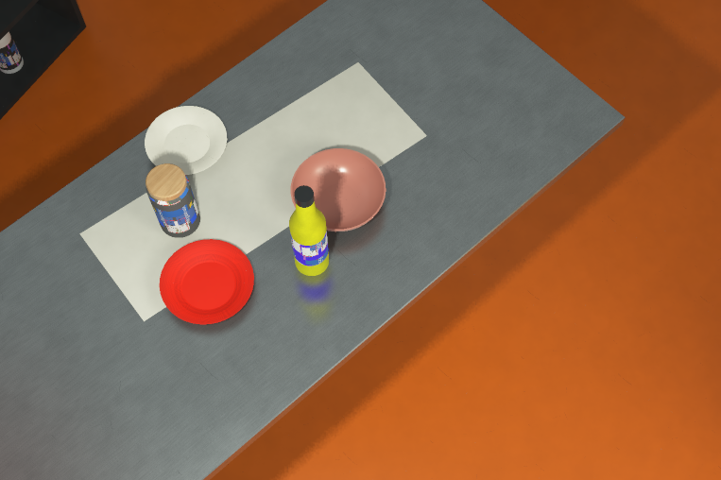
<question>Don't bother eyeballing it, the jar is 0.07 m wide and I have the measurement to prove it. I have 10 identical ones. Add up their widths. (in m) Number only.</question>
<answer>0.7</answer>
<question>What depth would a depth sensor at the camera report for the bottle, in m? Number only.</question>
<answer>1.63</answer>
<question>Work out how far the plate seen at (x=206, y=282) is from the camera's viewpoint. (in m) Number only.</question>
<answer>1.76</answer>
